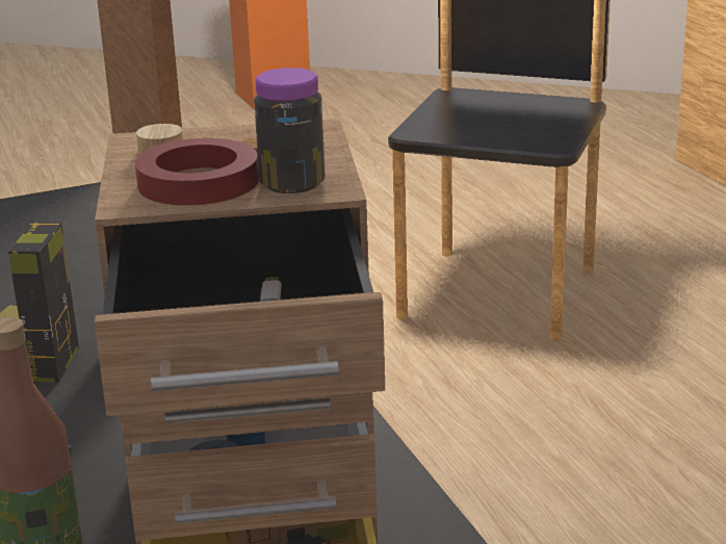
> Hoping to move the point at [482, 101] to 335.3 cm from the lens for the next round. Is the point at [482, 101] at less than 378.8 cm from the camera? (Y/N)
Y.
